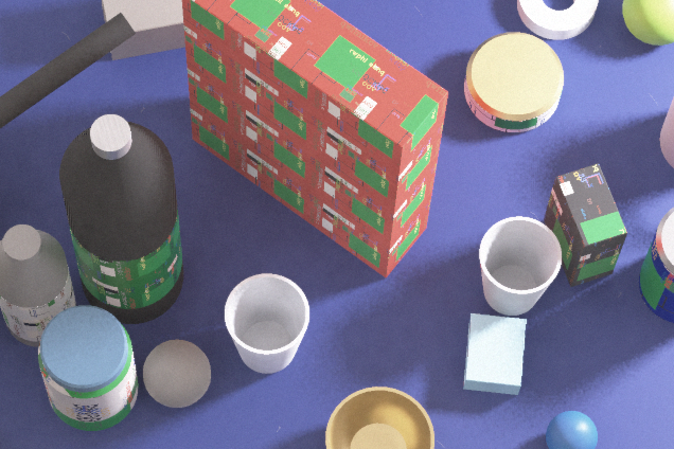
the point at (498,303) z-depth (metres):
2.08
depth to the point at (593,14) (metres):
2.2
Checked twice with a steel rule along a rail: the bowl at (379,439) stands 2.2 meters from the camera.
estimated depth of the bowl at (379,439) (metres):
2.2
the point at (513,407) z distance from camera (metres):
2.22
